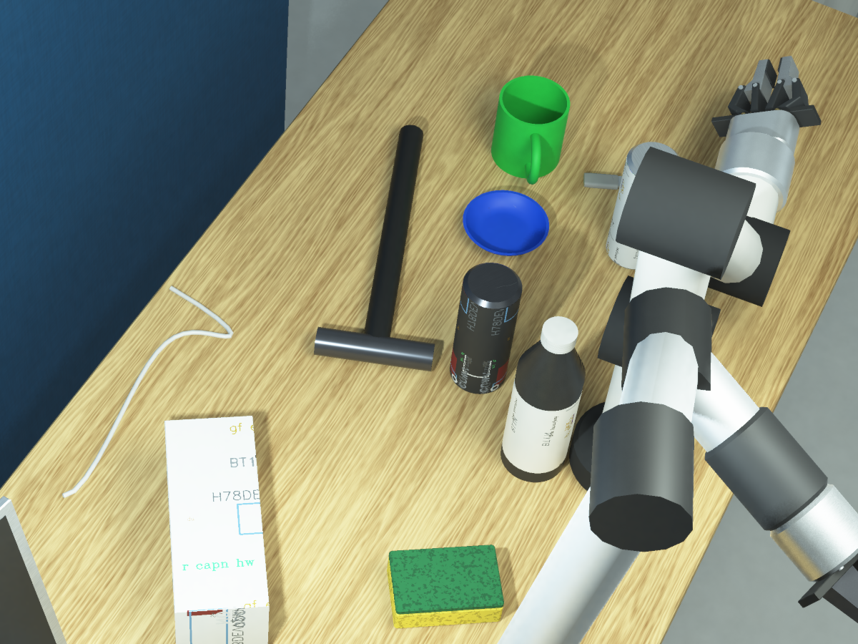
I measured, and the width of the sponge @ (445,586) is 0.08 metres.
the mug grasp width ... 0.09 metres.
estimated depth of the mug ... 2.33 metres.
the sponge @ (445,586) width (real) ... 0.08 metres.
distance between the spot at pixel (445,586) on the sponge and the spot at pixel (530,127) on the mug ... 0.63 metres.
